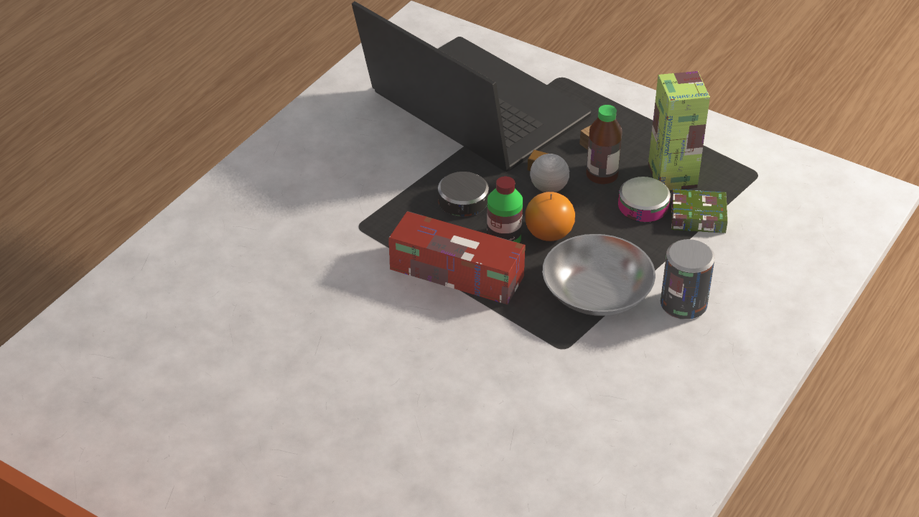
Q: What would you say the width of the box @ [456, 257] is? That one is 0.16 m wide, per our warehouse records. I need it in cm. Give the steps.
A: Physical size ≈ 16.0 cm (from the question)
So the width is 16.0 cm.
